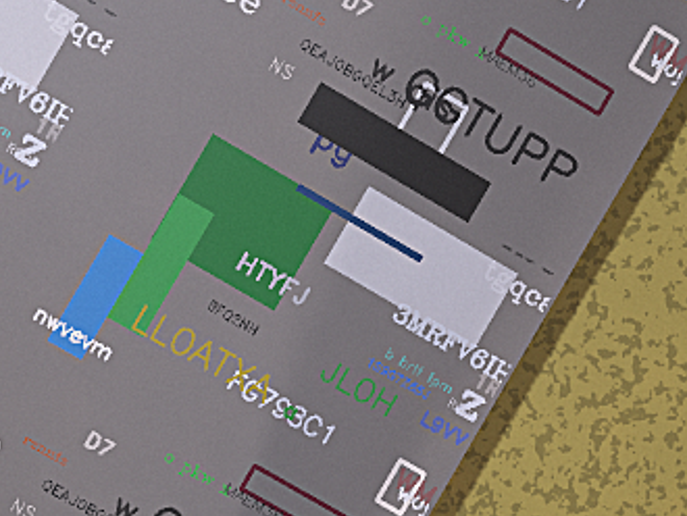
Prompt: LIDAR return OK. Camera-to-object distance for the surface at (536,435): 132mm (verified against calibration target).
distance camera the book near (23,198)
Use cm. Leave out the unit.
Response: 11.3

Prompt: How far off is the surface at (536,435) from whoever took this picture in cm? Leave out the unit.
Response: 13.2

